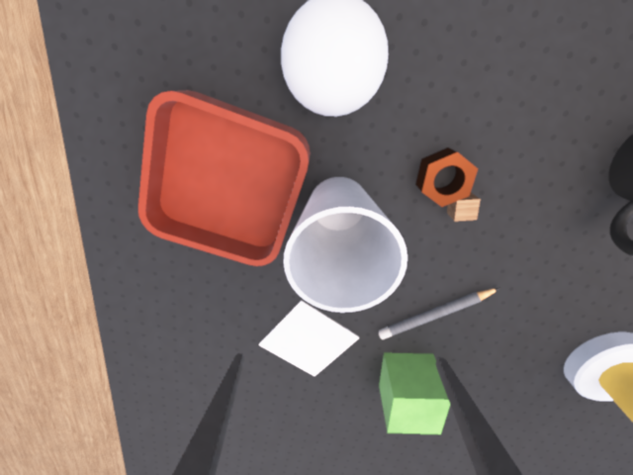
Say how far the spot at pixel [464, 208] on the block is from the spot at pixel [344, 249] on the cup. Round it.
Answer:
10 centimeters
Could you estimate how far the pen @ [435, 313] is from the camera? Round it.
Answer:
32 centimeters
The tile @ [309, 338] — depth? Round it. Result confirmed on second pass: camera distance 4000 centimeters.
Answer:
4000 centimeters can't be right. It looks like about 35 centimeters.
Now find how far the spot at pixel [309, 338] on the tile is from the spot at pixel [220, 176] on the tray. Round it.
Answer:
20 centimeters
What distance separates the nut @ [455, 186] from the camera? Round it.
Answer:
25 centimeters
